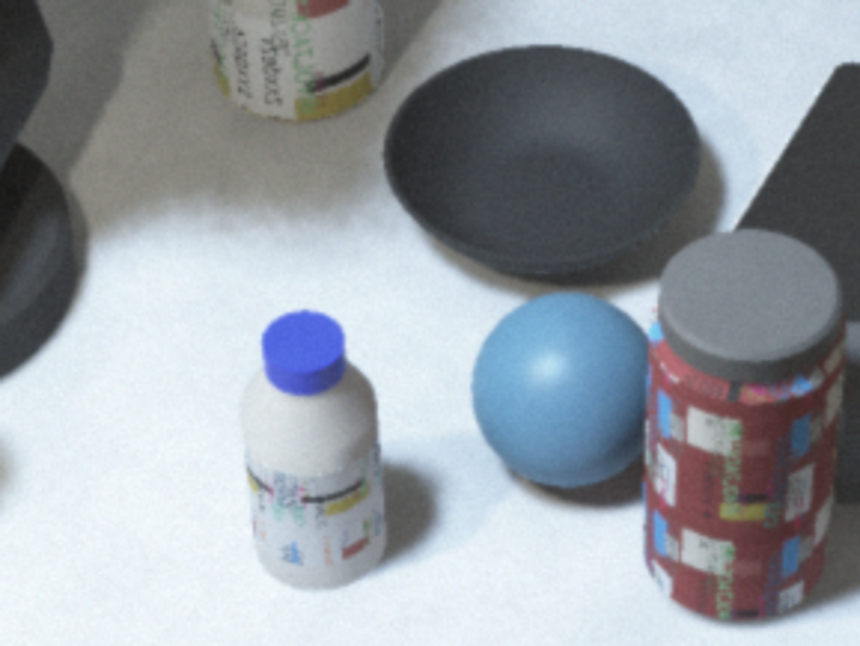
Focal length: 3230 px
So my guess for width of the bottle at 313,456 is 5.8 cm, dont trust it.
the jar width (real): 6.7 cm
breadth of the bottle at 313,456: 5 cm
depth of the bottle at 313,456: 115.9 cm
